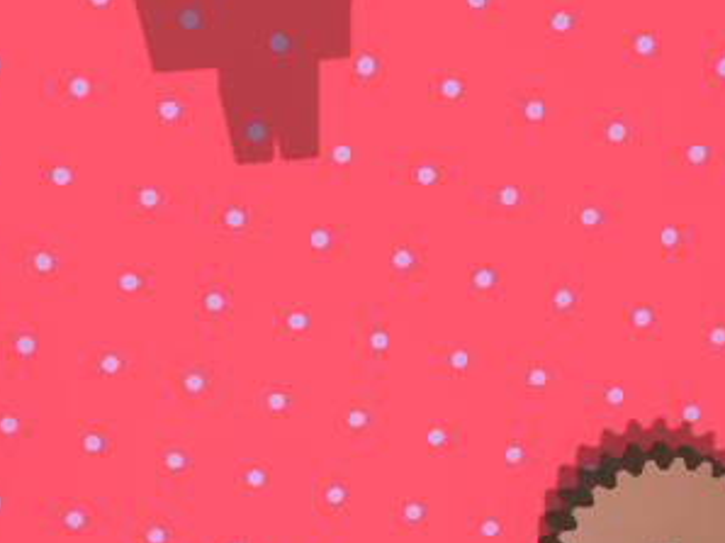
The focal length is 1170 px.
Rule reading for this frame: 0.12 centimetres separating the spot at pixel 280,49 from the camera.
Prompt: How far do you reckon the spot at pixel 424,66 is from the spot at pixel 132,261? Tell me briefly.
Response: Looks like 6.4 centimetres.

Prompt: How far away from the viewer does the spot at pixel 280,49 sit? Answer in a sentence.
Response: It looks closer to 21.3 centimetres, so I'd double-check that 0.12 centimetres.

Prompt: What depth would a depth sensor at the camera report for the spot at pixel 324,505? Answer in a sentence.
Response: I'd say 23.1 centimetres.

